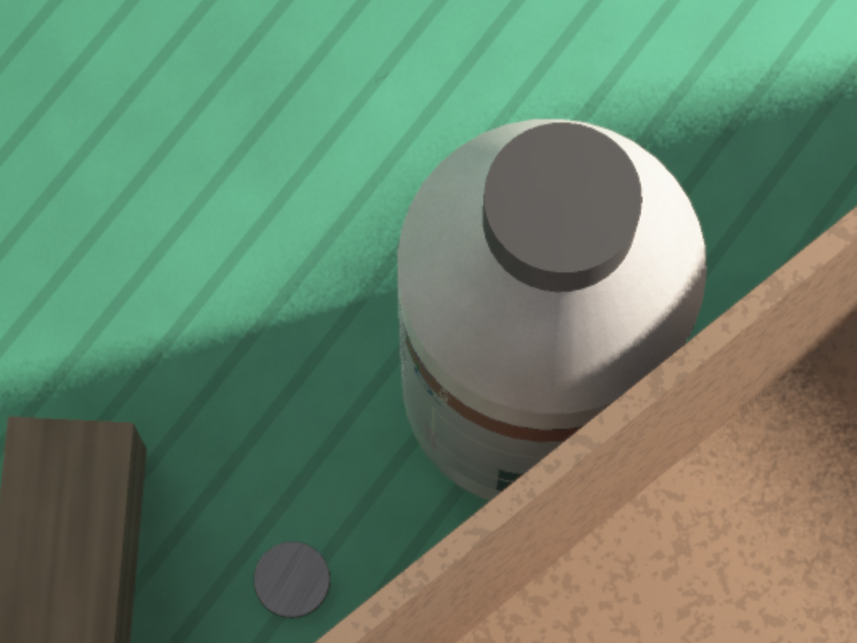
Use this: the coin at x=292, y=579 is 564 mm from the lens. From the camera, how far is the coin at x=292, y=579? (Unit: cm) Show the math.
Distance = 56.4 cm (from the question)
Answer: 56.4 cm
